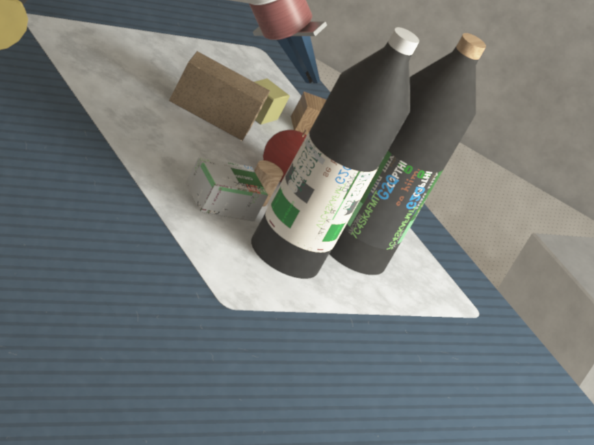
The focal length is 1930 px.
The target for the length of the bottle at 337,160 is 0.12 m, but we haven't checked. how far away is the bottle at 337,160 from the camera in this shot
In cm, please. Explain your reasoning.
Physical span ≈ 31.8 cm
Edges: (275, 269), (409, 32)
Span in pixels = √((409 − 275)² + (269 − 32)²) = 272 px
Depth = focal length × physical span / span in pixels = 1930 × 31.8 / 272 = 225.6 cm
